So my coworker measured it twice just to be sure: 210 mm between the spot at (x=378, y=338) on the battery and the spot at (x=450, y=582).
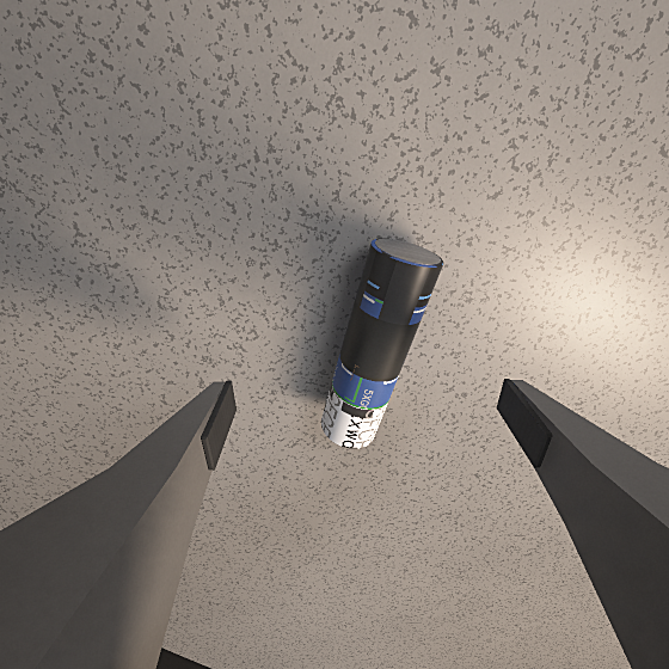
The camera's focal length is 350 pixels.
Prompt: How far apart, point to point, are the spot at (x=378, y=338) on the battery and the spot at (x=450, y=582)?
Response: 210 mm.

